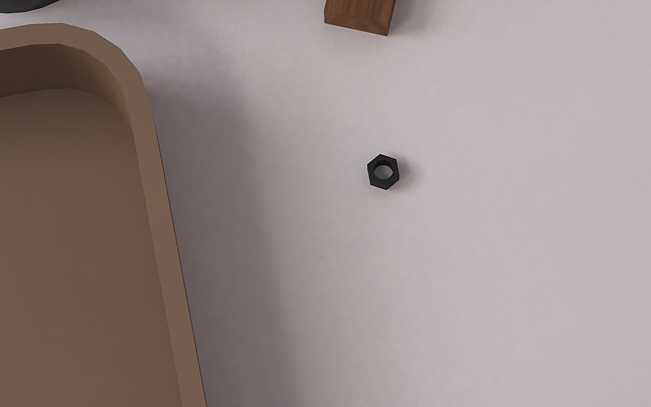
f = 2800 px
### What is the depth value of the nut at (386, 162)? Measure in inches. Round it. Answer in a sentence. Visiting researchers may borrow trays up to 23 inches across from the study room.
It's 36 inches away.

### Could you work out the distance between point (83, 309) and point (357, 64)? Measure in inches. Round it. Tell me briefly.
Close to 5 inches.

